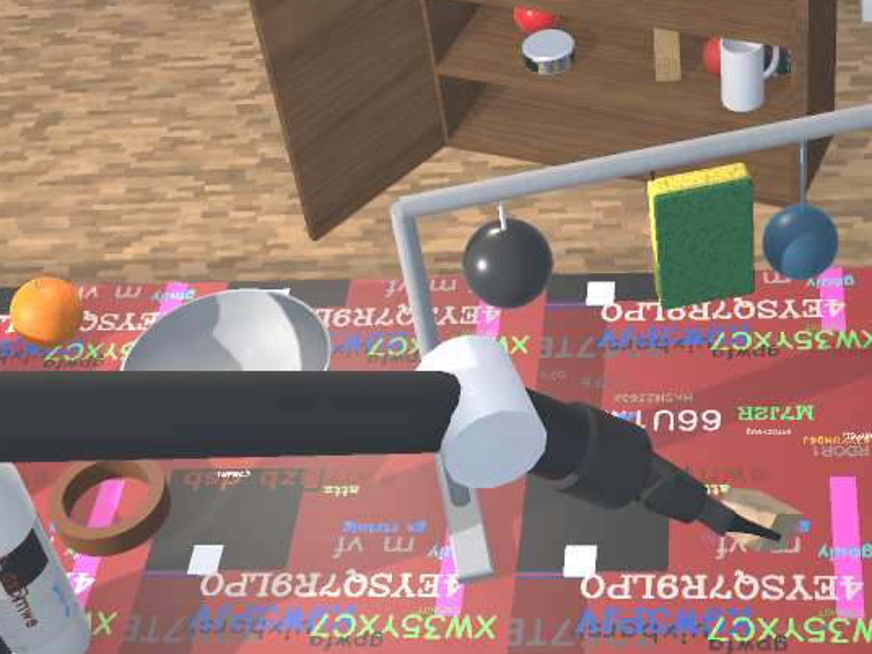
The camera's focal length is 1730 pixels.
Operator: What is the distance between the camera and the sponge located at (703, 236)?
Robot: It's 1.25 meters away.
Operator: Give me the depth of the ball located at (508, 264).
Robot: 1.24 meters, roughly.
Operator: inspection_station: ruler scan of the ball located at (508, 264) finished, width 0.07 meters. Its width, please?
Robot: The answer is 0.07 meters.
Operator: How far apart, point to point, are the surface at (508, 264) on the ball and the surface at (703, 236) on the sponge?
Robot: 0.16 meters
